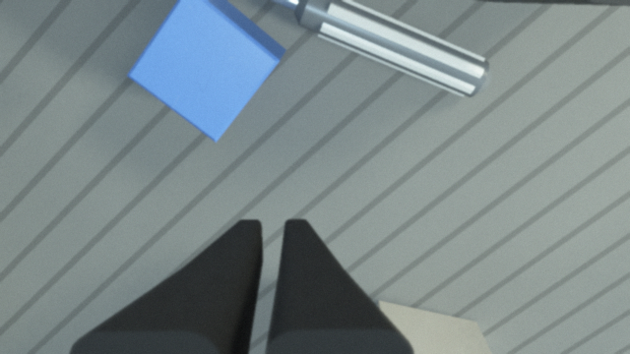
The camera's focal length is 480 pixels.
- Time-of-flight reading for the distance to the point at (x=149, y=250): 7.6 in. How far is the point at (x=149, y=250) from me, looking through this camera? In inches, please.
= 7.6
